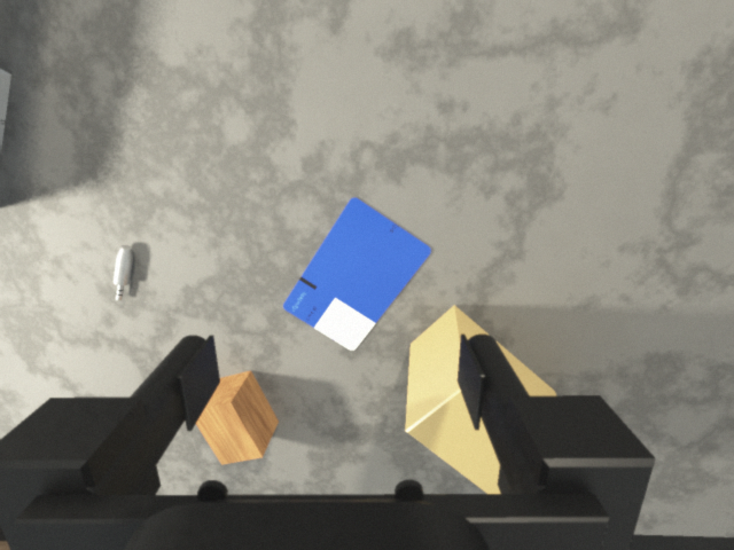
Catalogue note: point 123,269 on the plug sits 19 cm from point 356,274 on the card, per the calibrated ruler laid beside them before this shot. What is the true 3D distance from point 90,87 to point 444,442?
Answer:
Straight line: 33.9 cm.
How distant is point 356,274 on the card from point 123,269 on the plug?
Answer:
That's given as 19 cm.
